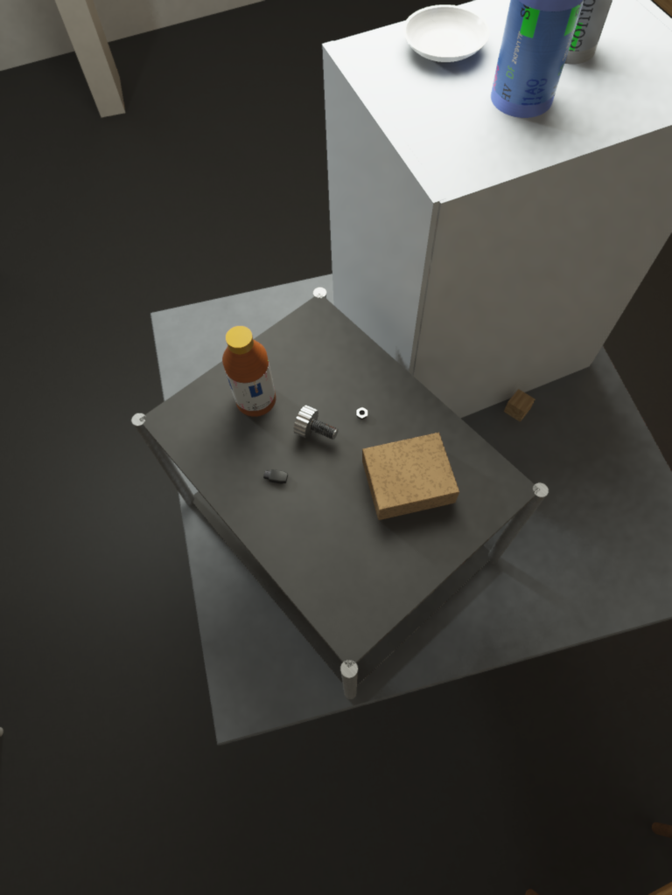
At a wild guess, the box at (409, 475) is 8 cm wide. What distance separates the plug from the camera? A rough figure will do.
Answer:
around 77 cm
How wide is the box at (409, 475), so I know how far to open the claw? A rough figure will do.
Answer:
around 10 cm
